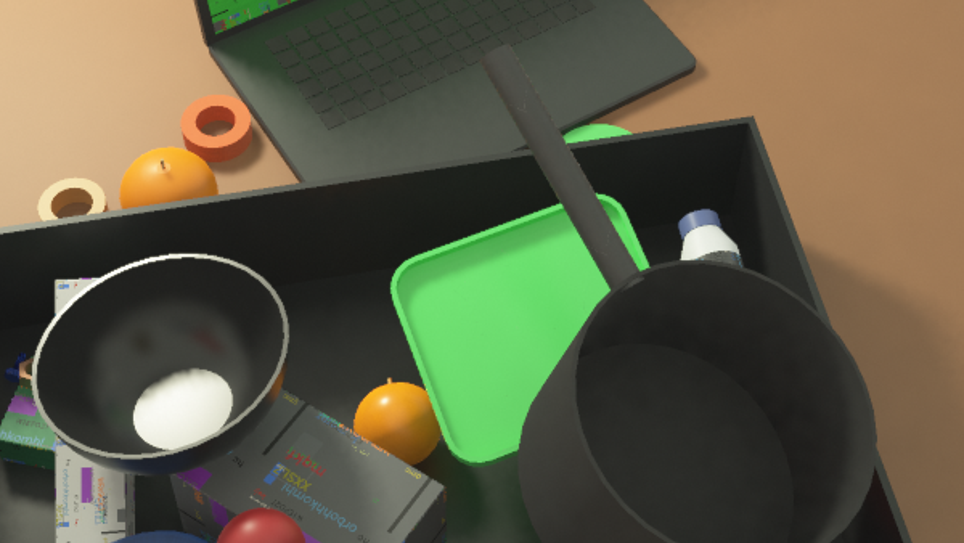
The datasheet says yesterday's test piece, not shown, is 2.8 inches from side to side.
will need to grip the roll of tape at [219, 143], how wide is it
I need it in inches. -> 2.2 inches
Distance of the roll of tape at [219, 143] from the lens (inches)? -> 56.5 inches
